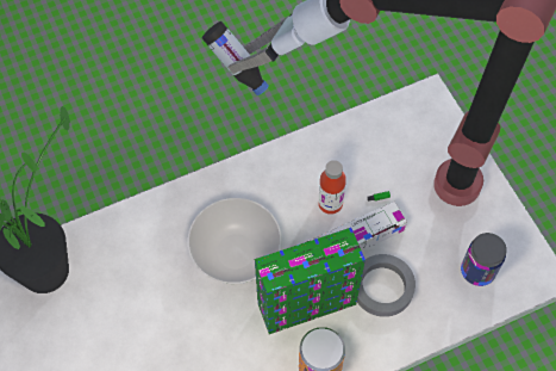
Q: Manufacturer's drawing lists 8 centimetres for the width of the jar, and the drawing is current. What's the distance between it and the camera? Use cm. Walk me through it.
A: Actual size ≈ 8.0 cm (given)
Endpoints: (466, 250), (500, 267)
Size in pixels = sqrt((500 - 466)^2 + (267 - 250)^2) = 38 px
Focal length ≈ 910 px
Distance from the camera = focal length * actual size / size in pixels = 910 * 8.0 / 38 = 191.6 cm
